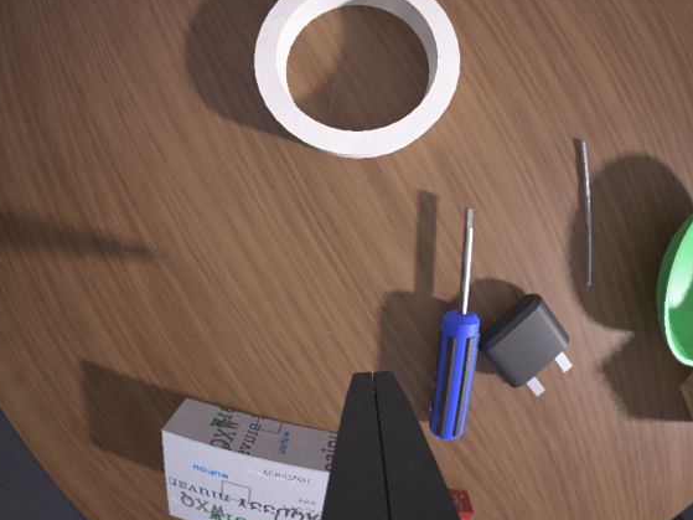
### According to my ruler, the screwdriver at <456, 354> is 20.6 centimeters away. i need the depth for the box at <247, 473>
It's 20.4 centimeters away.

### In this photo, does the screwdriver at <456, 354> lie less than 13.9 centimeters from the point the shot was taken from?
Nope.

